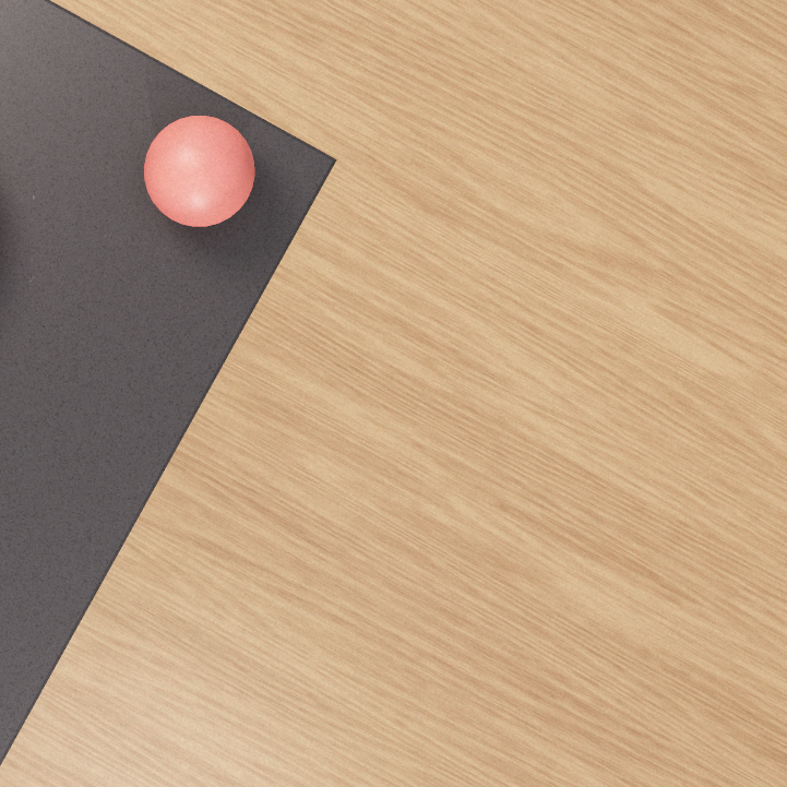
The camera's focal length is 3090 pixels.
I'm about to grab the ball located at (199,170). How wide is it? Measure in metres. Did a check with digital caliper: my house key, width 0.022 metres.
~0.06 metres.
